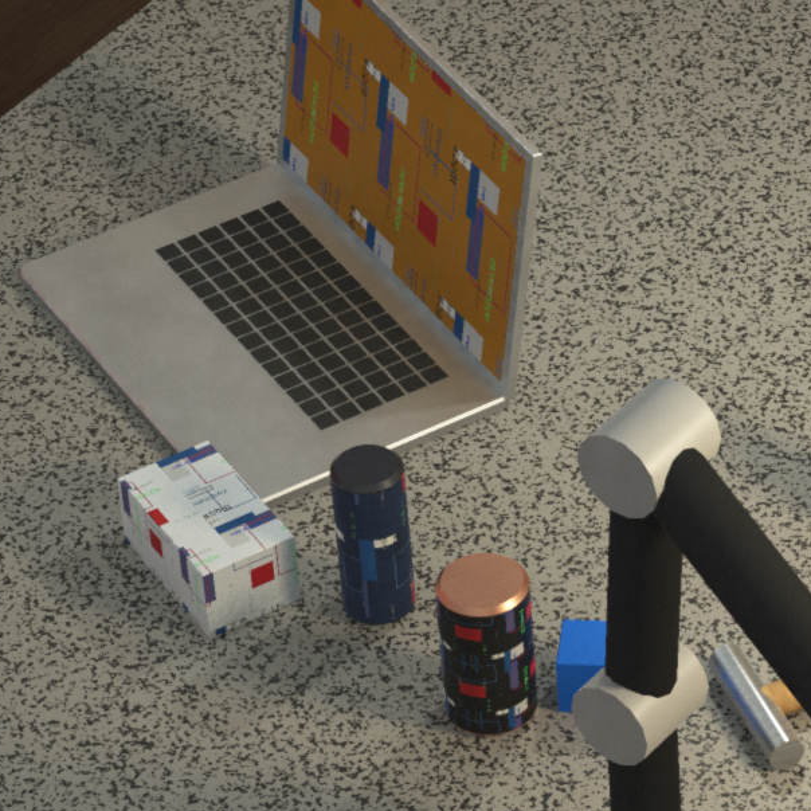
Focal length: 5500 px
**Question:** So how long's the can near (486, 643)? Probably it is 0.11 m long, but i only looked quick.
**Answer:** About 0.13 m.

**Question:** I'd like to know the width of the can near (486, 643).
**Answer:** About 0.06 m.

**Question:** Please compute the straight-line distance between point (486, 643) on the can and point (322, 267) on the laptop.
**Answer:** About 0.55 m.

